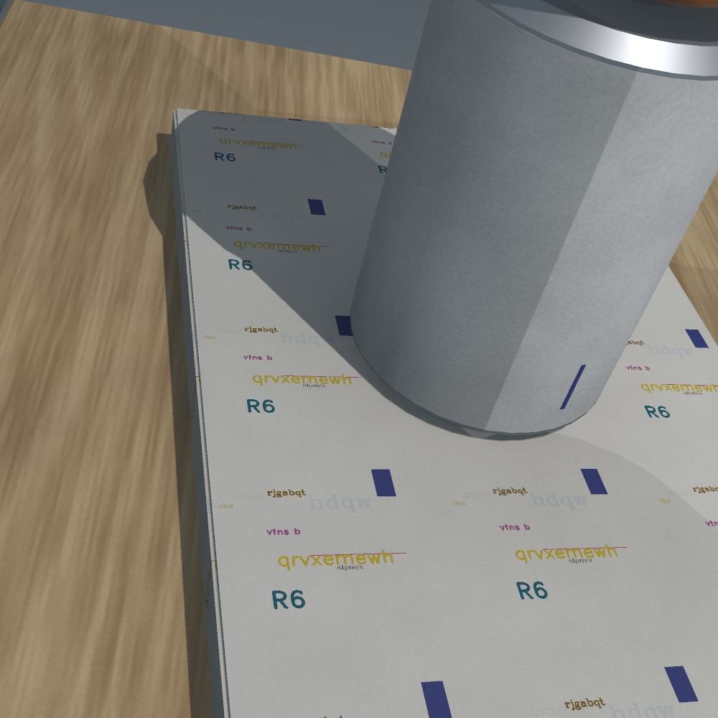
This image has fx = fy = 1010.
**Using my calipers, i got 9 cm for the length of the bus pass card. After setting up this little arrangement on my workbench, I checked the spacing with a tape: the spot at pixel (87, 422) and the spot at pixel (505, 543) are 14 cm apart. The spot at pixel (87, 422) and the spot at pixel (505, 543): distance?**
It comes to 14 cm.

